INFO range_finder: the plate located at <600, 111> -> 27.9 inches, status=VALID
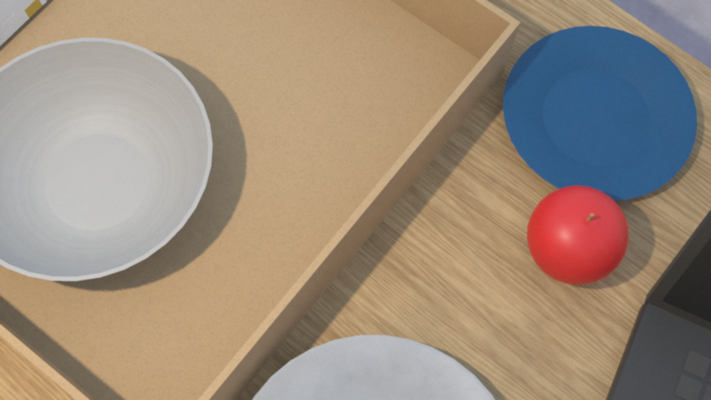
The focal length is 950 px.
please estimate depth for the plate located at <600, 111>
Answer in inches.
27.9 inches

